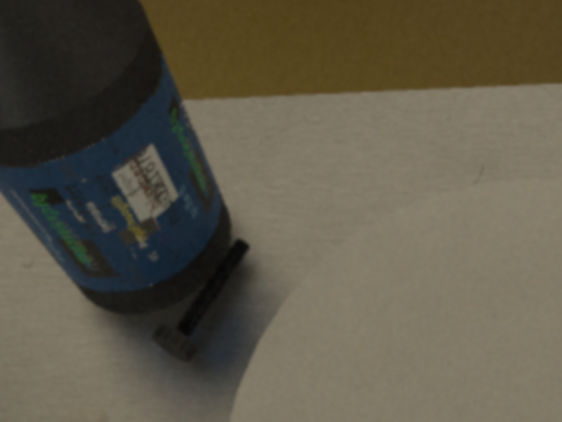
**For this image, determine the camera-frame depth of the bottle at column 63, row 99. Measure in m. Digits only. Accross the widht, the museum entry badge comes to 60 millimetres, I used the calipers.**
0.168

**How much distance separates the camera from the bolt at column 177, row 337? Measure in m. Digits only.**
0.217

